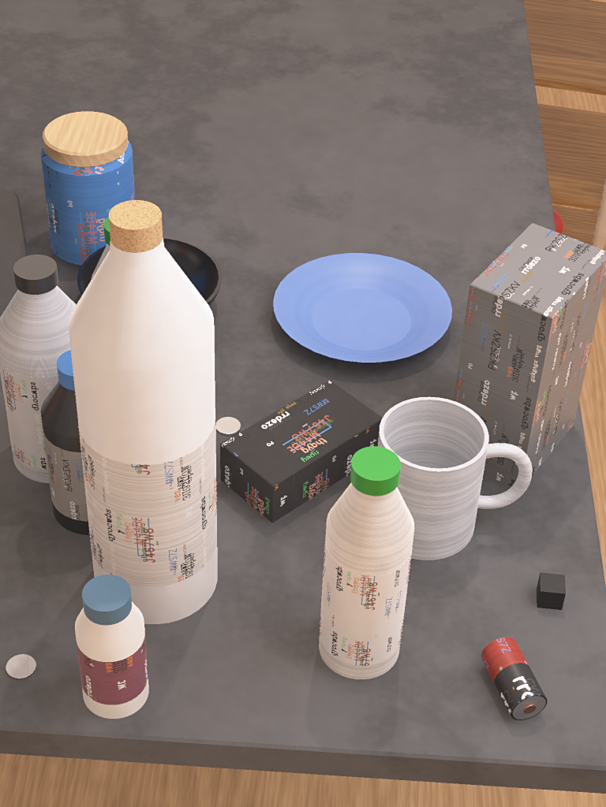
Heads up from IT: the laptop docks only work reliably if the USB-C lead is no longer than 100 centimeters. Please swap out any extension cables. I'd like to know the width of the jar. 7.8 centimeters
